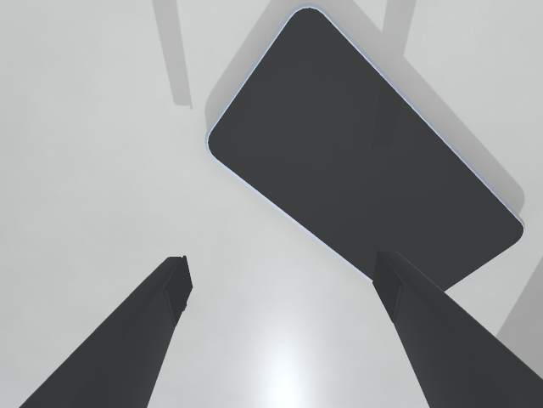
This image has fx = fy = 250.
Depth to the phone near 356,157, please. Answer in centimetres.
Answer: 11
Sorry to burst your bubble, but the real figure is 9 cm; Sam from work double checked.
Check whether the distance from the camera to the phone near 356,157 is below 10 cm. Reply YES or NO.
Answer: YES
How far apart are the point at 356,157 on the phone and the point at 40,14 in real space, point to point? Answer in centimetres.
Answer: 12
